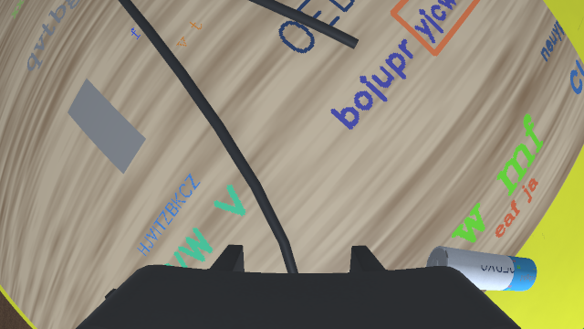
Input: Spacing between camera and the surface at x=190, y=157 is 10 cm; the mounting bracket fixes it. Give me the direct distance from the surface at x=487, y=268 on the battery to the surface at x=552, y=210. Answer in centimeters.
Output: 5.9 cm
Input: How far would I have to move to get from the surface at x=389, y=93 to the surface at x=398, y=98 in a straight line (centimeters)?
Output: 0.4 cm
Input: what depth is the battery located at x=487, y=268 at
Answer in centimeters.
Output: 9 cm
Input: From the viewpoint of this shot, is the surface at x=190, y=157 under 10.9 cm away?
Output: Yes
